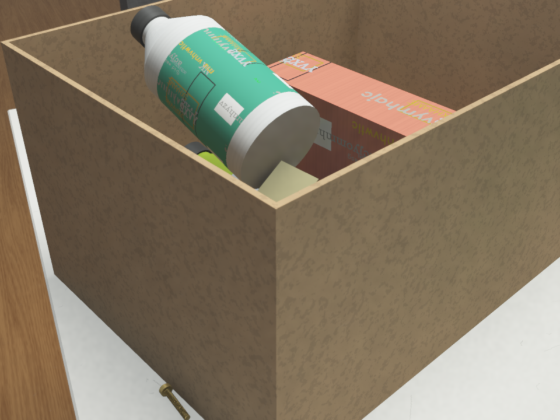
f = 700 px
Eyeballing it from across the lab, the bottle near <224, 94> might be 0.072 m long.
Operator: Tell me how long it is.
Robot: approx. 0.164 m
